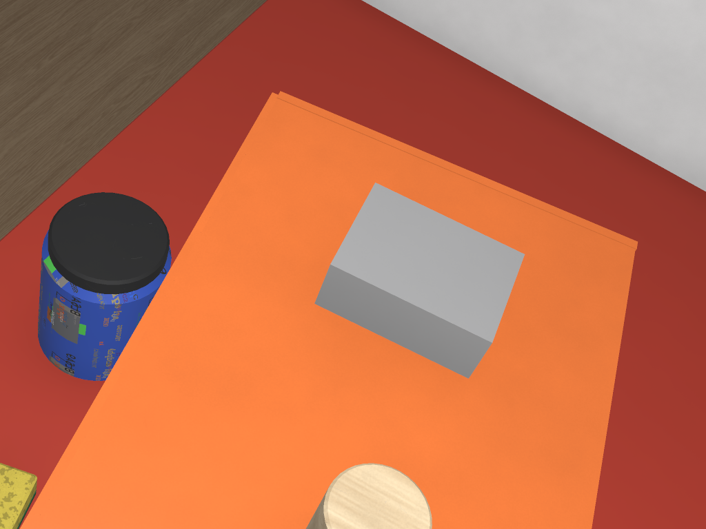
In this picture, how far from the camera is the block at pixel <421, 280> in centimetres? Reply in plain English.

Depth: 45 cm.

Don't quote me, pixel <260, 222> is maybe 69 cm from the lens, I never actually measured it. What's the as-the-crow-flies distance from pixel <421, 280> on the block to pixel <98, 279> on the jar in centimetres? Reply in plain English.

31.5 cm or so.

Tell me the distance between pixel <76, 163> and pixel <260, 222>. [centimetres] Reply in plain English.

Looks like 163.6 cm.

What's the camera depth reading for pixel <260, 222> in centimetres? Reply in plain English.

48.5 cm.

